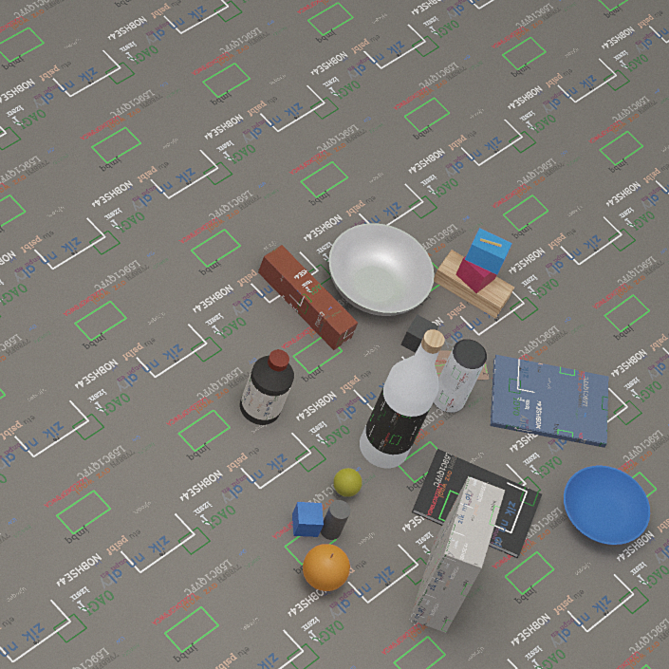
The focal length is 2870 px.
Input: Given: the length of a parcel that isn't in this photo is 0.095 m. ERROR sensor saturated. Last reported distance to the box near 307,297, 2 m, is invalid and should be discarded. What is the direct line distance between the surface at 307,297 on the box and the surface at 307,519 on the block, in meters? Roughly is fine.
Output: I get 0.4 m.
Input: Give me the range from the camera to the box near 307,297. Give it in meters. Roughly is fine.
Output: Depth: 4.4 m.
